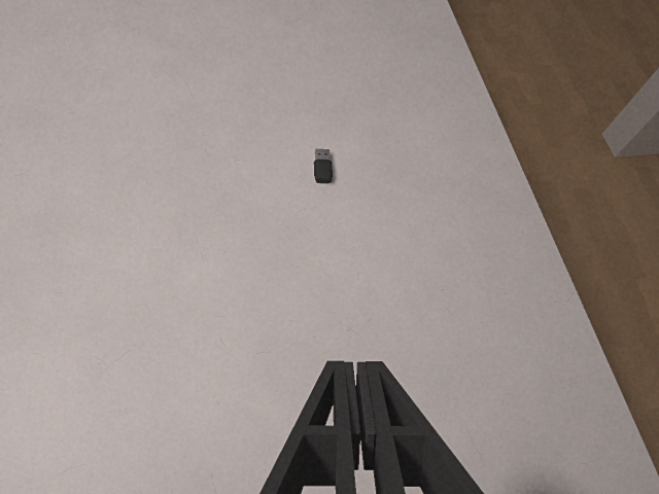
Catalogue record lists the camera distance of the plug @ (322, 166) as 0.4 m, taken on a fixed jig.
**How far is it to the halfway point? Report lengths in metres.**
0.2 m

